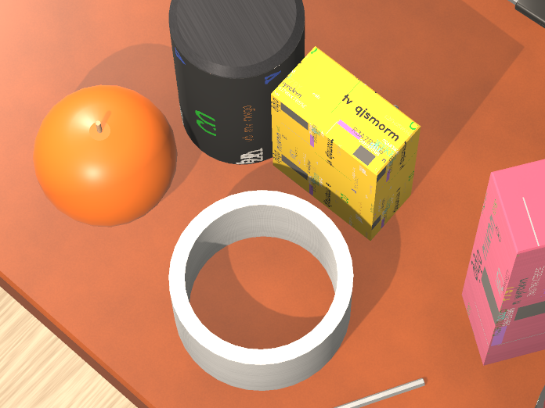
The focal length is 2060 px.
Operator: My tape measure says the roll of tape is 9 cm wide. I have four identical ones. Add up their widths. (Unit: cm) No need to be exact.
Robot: Going by the figure you gave, it's 36 cm.
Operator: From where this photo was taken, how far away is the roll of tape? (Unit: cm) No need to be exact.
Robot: 106 cm.
